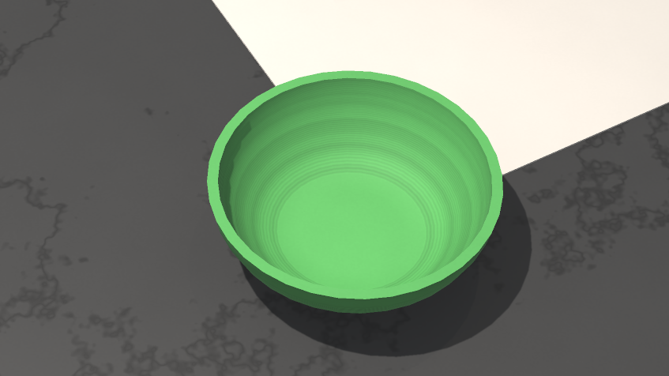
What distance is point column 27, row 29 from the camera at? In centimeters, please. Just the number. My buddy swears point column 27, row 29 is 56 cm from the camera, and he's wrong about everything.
52.3
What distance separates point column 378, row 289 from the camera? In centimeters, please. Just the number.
42.8
